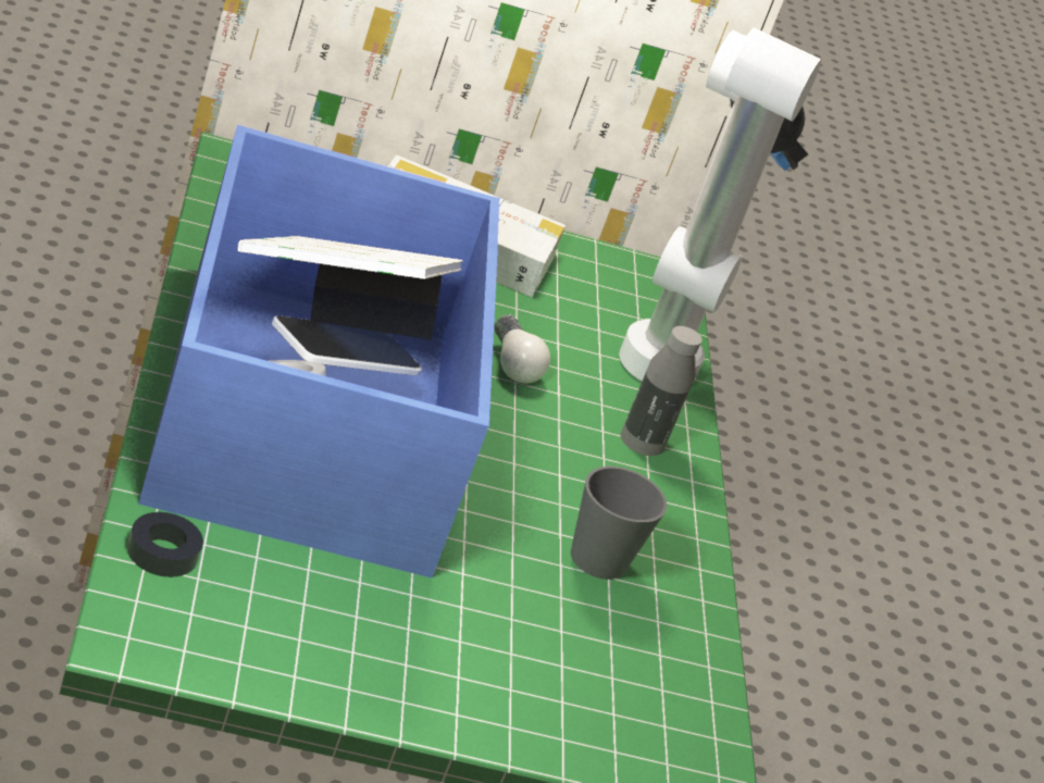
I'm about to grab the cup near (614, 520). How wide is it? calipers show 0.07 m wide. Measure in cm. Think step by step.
Actual size ≈ 7.0 cm (as stated)
Answer: 7.0 cm
